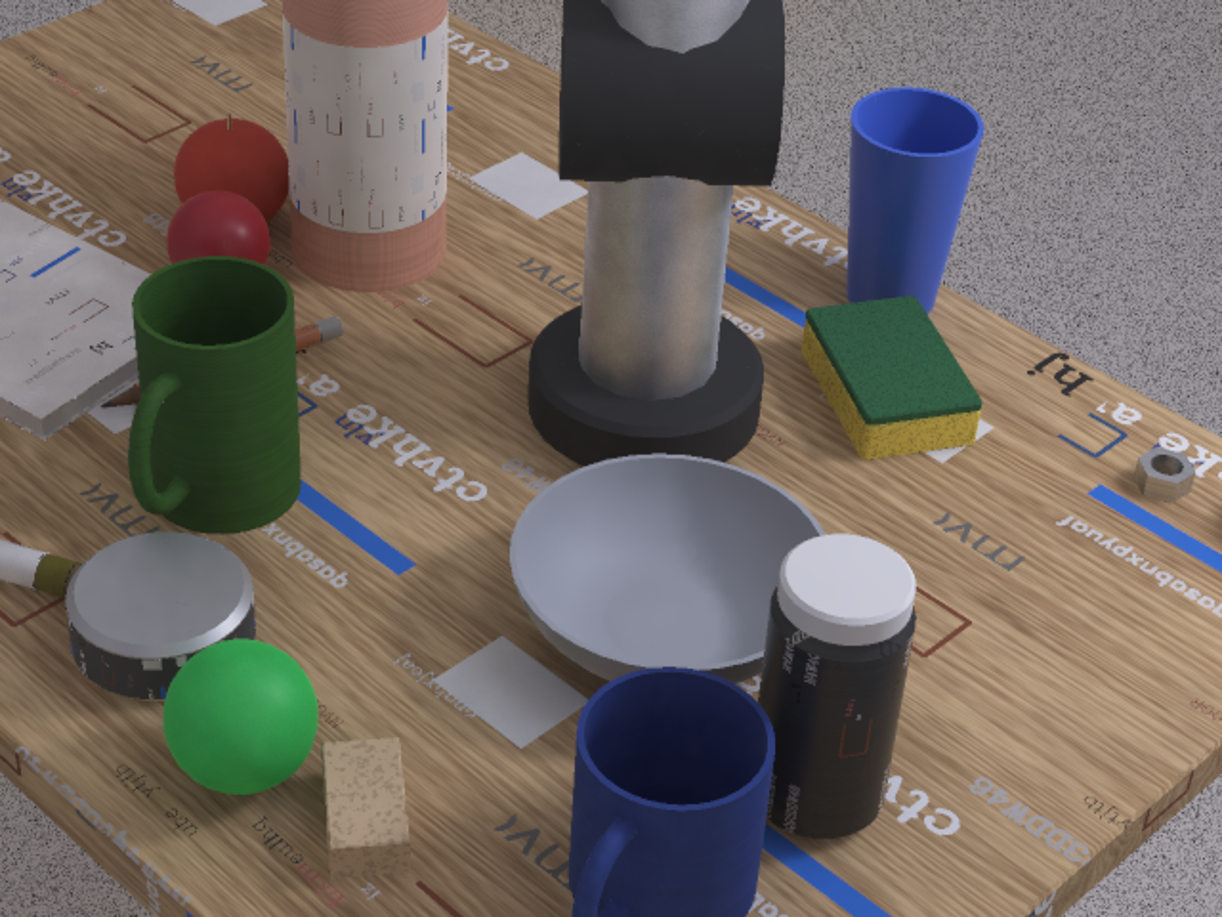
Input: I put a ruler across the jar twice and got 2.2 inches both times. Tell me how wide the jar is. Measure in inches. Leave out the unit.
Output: 2.2
